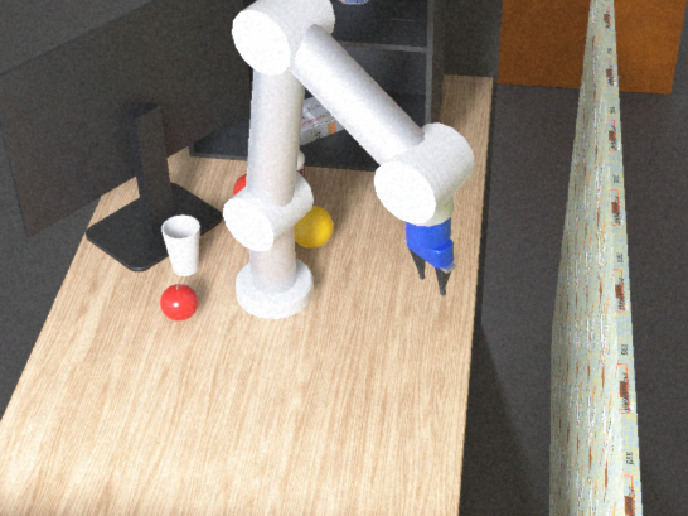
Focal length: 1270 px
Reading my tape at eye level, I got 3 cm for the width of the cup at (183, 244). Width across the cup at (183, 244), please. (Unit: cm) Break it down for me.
True span ≈ 3.0 cm (your figure)
There's nothing to calculate: the width is 3.0 cm.
